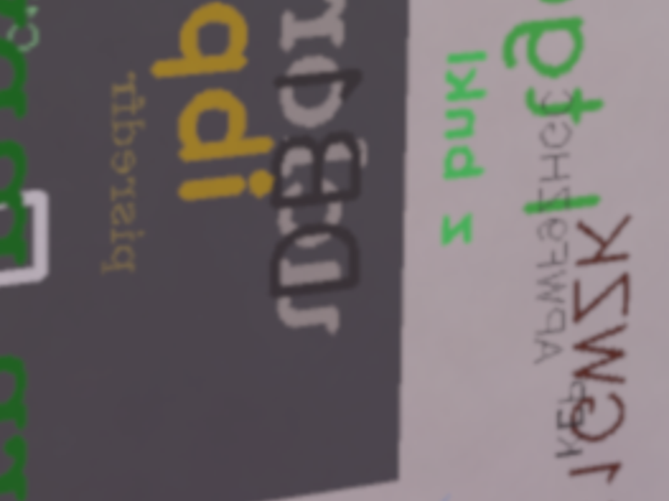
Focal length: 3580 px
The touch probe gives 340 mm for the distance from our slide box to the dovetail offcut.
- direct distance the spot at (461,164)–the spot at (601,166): 9 mm
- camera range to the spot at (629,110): 201 mm
